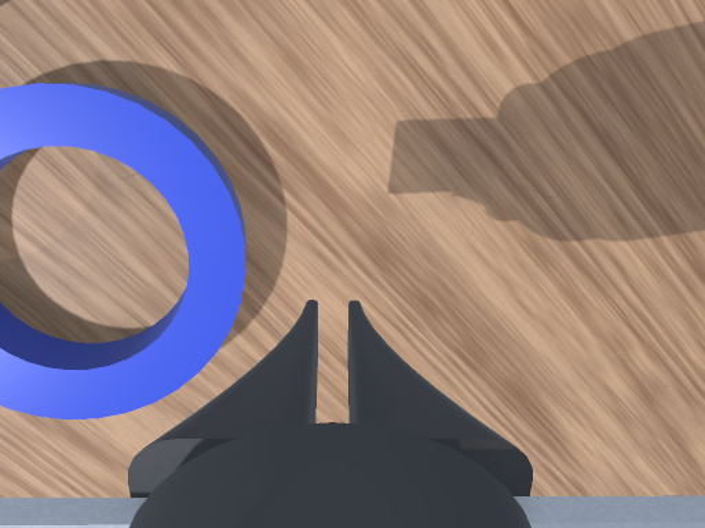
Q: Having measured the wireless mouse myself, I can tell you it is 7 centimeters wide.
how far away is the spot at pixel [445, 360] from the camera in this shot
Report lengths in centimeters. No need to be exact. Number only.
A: 27
